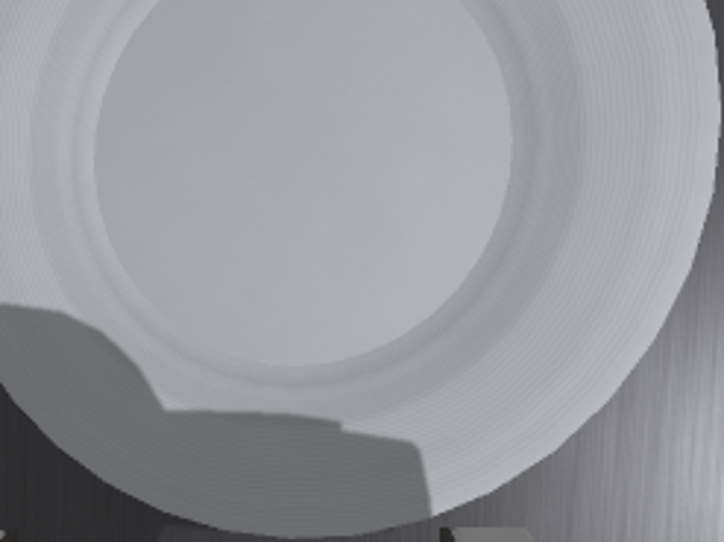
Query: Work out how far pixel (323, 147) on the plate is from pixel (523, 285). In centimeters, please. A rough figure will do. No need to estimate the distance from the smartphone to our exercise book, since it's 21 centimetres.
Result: 5 centimetres.
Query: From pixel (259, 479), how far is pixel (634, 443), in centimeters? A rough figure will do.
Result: 8 centimetres.
